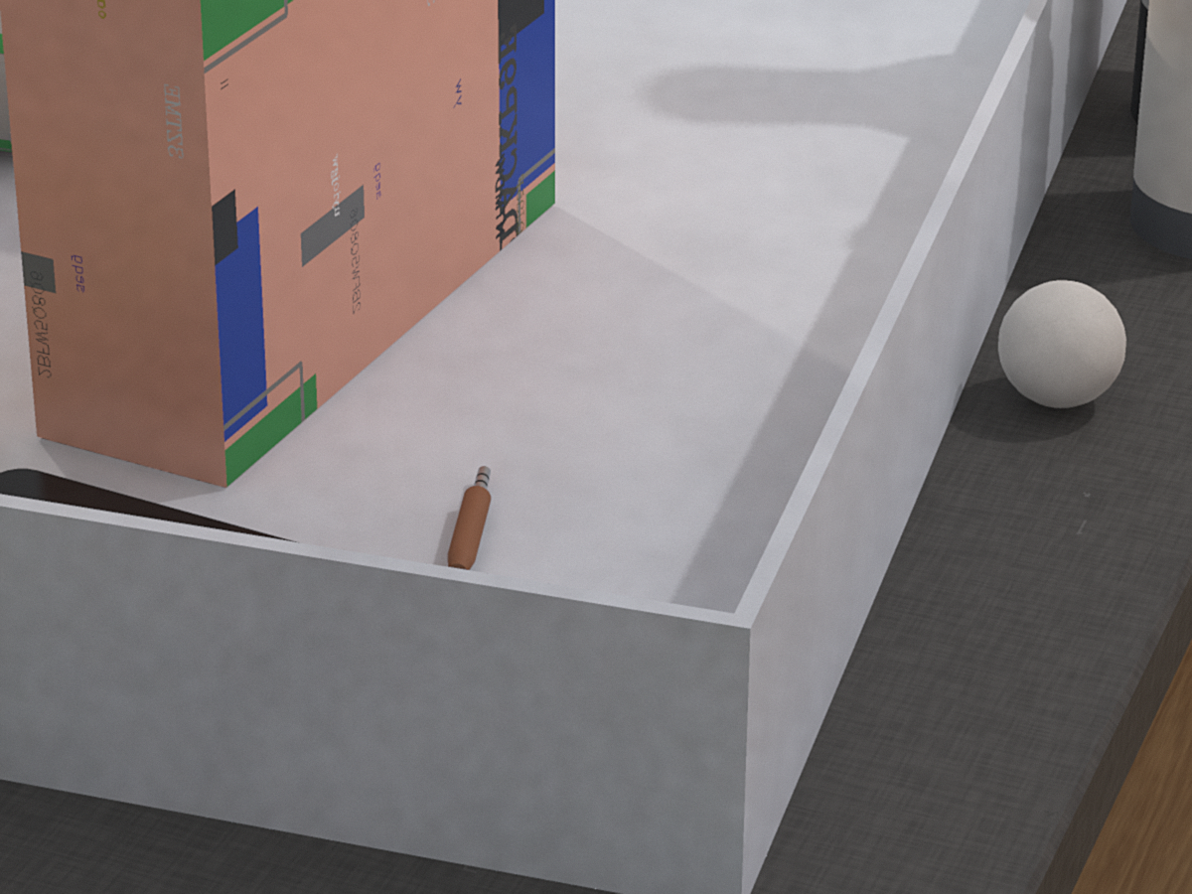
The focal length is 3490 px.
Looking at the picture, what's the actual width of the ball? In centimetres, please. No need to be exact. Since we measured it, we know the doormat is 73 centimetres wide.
3 centimetres

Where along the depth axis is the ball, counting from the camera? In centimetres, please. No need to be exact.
94 centimetres

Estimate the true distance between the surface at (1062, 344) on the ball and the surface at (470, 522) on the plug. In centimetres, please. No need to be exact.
17 centimetres

